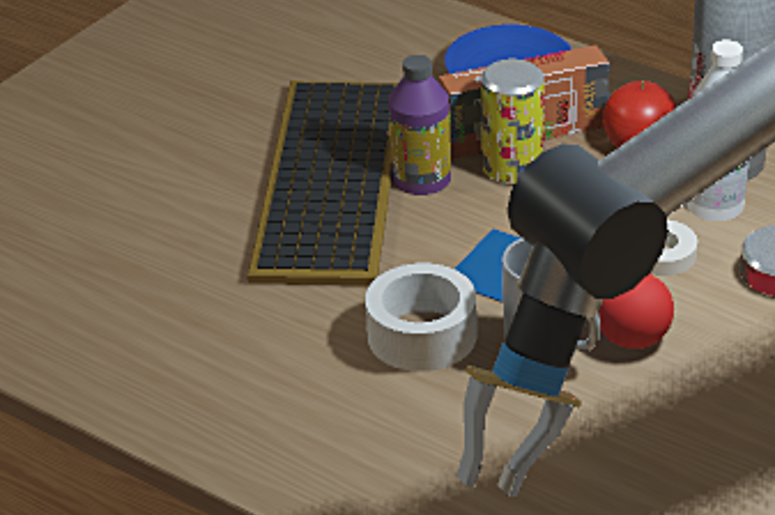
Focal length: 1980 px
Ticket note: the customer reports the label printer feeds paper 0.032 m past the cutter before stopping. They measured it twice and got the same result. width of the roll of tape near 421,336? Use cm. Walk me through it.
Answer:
Depth ≈ 189.2 cm
Edges: (366, 318), (474, 318)
Size in the image = 474 - 366 = 108 px
Actual size = depth · size in the image / focal length = 189.2 · 108 / 1980 = 10.3 cm
